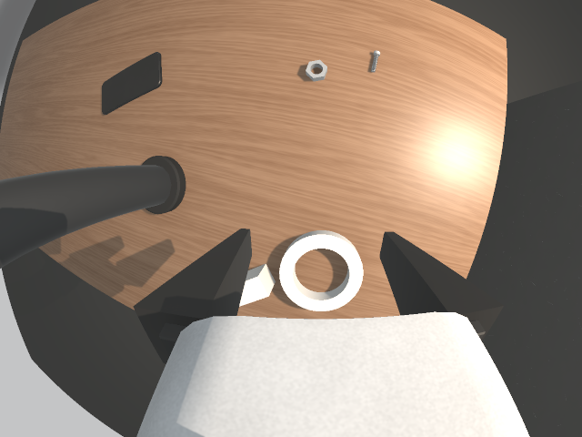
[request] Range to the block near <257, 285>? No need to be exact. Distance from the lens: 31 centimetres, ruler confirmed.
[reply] 31 centimetres
